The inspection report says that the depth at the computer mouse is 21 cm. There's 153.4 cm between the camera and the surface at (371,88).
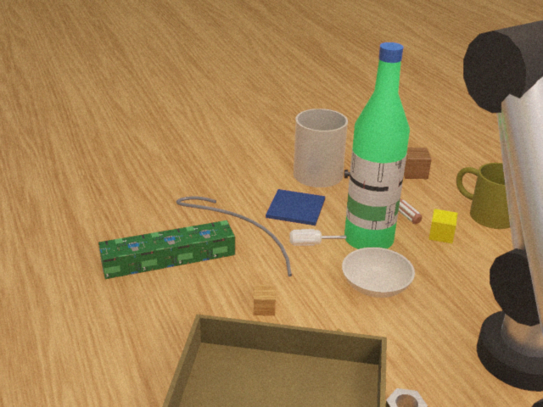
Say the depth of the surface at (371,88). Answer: Along the camera's viewing axis, the surface at (371,88) is 153.4 cm out.
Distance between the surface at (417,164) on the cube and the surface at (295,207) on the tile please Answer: A straight line from the surface at (417,164) on the cube to the surface at (295,207) on the tile would be 23.9 cm long.
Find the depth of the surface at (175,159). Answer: The camera sees the surface at (175,159) at a depth of 124.1 cm.
